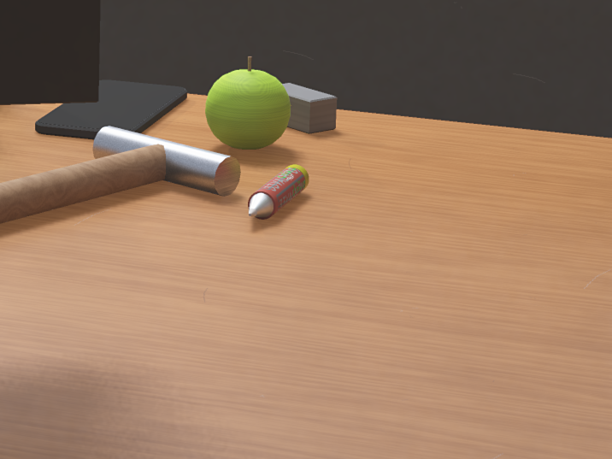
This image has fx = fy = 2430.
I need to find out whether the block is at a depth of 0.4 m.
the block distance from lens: 1.8 m
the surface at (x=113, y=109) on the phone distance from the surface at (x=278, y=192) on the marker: 0.3 m
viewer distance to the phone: 1.8 m
